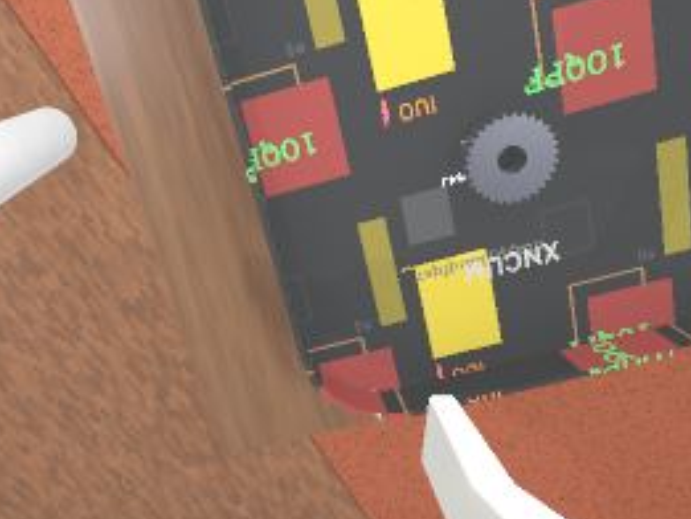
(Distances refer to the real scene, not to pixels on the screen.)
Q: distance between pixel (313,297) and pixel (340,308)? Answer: 13 millimeters
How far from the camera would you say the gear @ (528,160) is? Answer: 270 millimeters
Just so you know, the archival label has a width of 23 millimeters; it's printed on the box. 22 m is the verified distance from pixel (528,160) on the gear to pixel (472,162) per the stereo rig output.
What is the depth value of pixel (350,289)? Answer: 286 millimeters
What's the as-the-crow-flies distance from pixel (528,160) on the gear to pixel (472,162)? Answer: I think there's been a mix-up: it looks like 22 millimeters, not 22 m.
